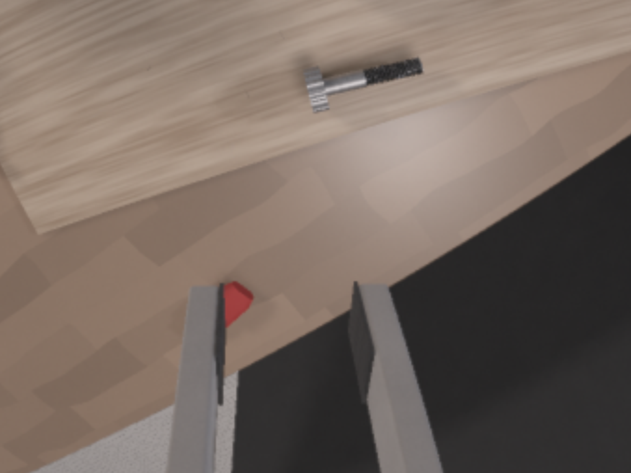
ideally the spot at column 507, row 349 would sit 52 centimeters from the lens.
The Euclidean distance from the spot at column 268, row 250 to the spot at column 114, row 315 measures 9.5 centimeters.
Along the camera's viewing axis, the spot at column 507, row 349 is 65.2 centimeters out.
